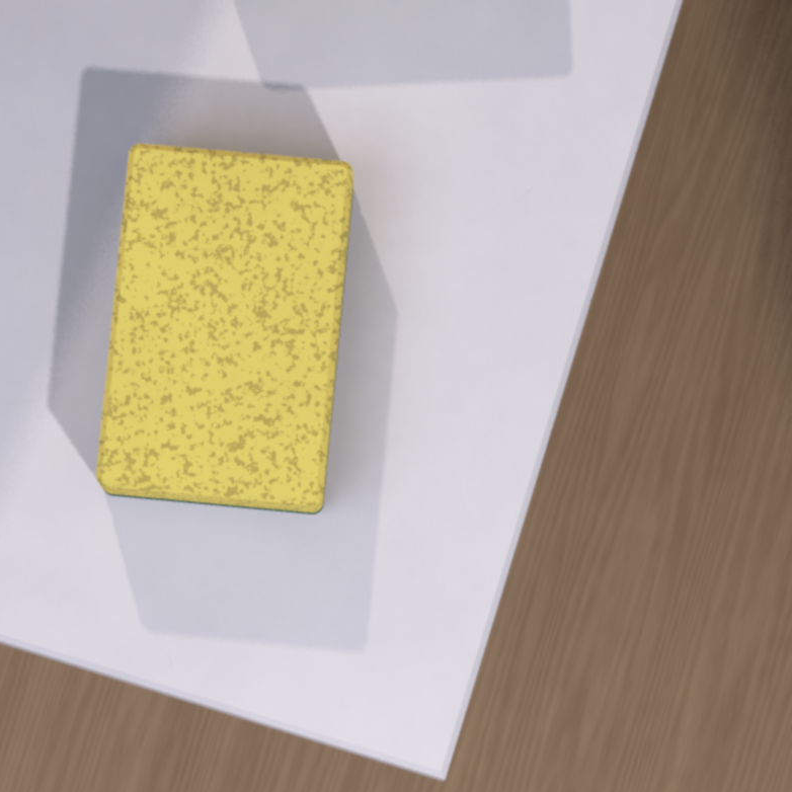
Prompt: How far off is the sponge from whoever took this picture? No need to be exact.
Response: I'd estimate 45 inches.

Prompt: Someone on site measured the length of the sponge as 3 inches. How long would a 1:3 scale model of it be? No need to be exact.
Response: Going by the figure you gave, it's 1 inch.

